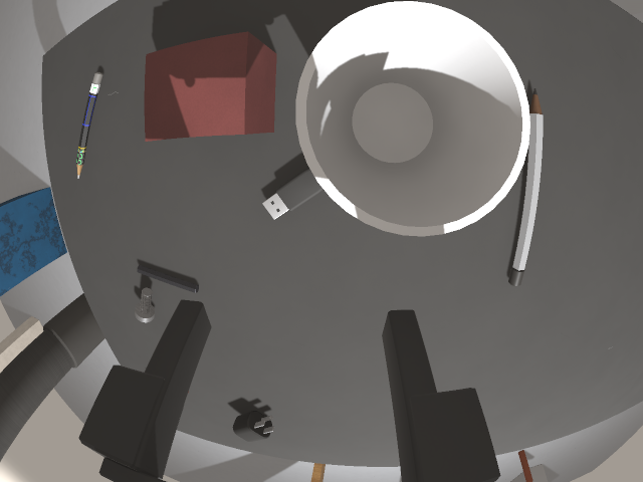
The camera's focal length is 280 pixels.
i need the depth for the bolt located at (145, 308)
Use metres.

That's 0.2 meters.

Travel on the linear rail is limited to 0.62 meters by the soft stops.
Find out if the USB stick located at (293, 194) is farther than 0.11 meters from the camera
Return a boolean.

true

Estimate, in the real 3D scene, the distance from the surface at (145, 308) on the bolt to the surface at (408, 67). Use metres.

Around 0.25 meters.

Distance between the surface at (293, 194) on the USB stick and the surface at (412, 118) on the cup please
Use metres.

Looks like 0.08 meters.

